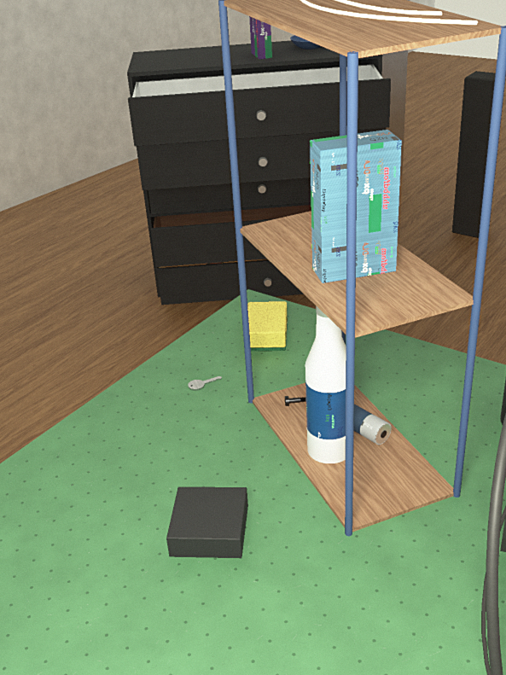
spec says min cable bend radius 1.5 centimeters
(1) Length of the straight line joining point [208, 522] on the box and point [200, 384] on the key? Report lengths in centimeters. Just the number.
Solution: 33.3
